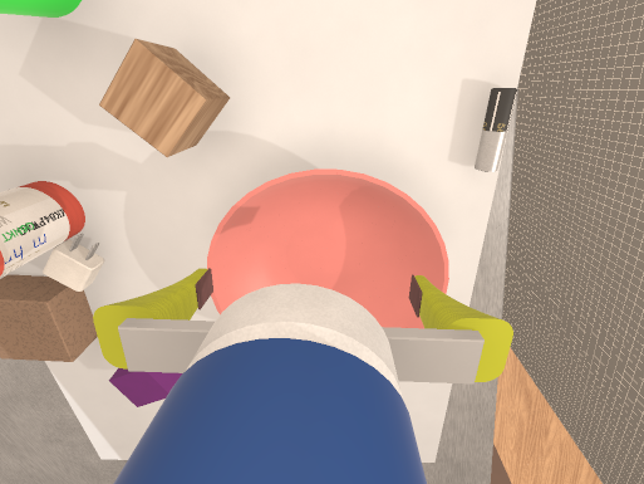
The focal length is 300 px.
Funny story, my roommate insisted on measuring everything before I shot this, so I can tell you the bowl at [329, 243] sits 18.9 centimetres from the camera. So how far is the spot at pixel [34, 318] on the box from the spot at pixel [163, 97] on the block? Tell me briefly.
17.5 centimetres
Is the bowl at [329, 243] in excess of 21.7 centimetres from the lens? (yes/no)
no
